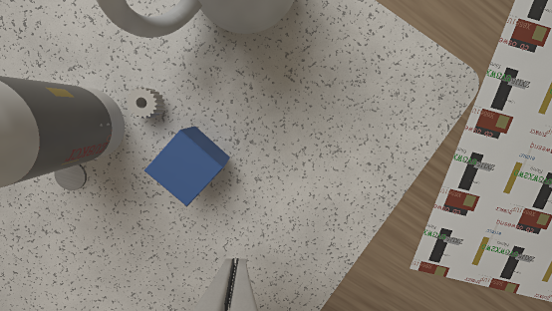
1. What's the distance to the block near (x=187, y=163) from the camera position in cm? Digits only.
14
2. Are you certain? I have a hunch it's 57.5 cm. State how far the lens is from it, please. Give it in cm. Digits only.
14
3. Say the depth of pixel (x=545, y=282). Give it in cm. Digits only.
21.1
